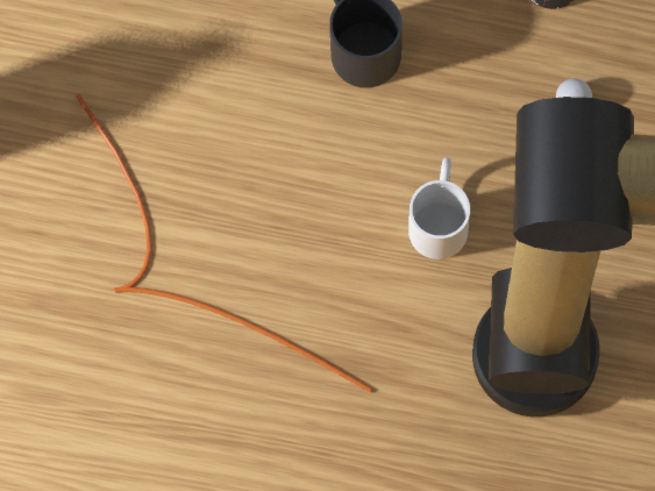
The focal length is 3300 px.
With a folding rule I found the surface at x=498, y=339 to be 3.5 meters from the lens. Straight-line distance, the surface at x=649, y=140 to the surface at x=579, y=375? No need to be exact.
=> 0.6 meters
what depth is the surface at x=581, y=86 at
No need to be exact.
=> 3.7 meters
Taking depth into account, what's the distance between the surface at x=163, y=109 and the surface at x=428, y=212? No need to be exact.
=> 0.3 meters
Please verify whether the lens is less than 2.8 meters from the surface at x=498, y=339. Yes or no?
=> No
